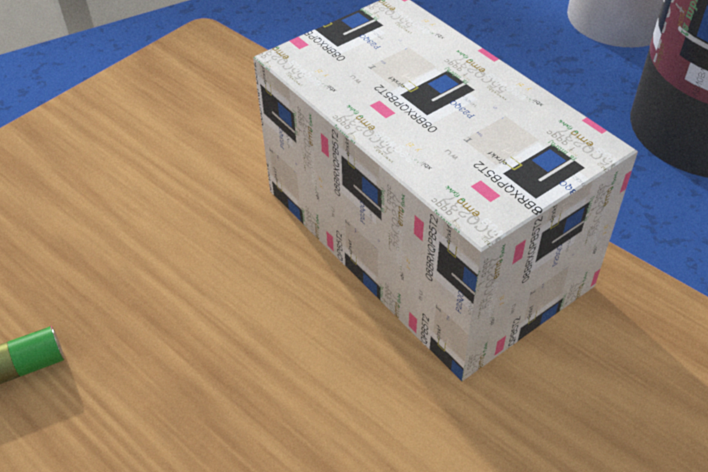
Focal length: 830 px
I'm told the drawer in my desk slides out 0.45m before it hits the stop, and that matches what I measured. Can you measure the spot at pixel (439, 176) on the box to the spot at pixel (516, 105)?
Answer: 0.048m.
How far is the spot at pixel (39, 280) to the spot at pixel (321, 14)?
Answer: 0.228m.
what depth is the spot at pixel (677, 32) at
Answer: 0.358m.
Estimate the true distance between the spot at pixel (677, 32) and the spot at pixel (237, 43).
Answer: 0.232m.
